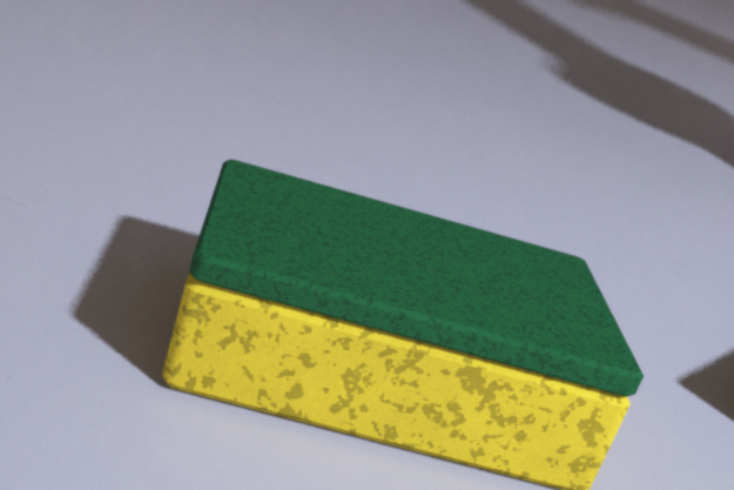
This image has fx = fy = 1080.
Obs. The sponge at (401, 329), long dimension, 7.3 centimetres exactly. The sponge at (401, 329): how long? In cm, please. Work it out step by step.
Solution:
Physical size = 7.3 cm (as stated)
No estimate is needed, so the answer is 7.3 cm.
